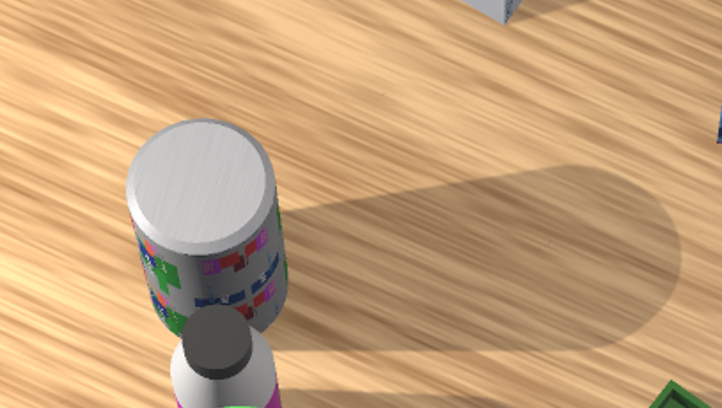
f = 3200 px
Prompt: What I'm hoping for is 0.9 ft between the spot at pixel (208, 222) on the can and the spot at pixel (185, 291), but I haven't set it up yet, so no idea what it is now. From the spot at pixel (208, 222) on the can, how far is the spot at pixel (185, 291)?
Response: 0.2 ft

